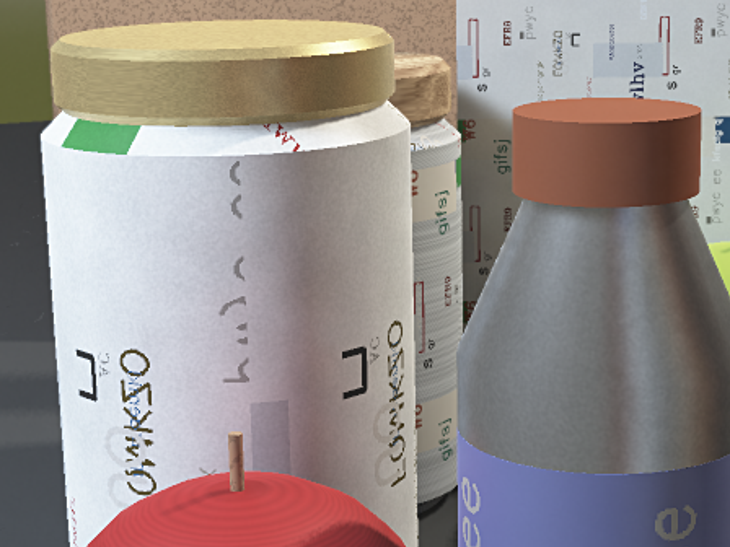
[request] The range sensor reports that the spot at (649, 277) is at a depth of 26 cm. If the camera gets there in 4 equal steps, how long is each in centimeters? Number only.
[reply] 6.5
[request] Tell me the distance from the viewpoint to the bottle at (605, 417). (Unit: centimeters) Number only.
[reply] 25.7
